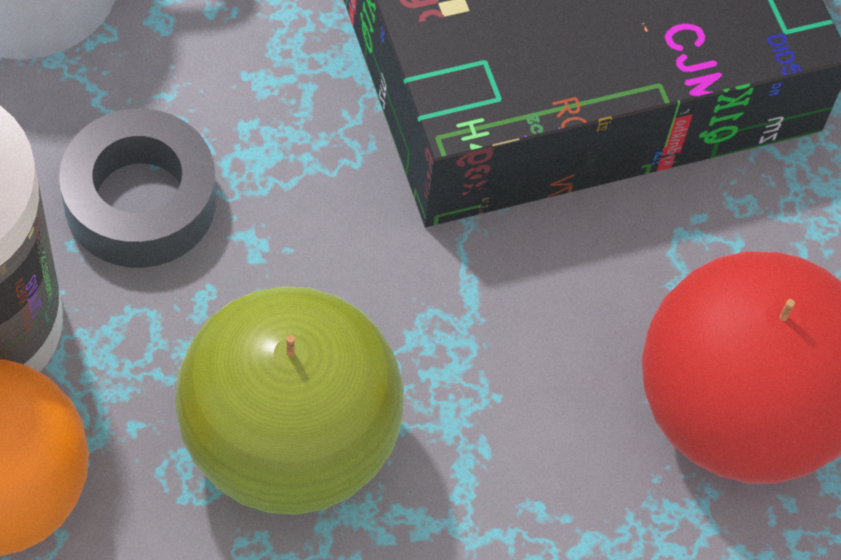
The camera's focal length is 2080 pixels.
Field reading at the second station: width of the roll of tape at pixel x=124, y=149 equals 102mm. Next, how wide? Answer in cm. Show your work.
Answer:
True span ~ 10.2 cm (from the question)
So the width is 10.2 cm.
